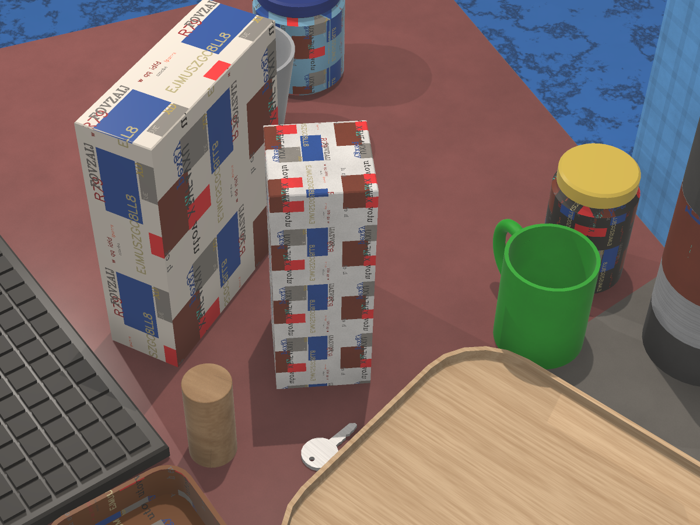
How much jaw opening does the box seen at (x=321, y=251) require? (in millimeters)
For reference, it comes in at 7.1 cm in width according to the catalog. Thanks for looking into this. 71
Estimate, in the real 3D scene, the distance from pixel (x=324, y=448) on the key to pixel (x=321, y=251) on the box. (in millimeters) 150
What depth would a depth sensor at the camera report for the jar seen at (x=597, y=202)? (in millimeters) 947
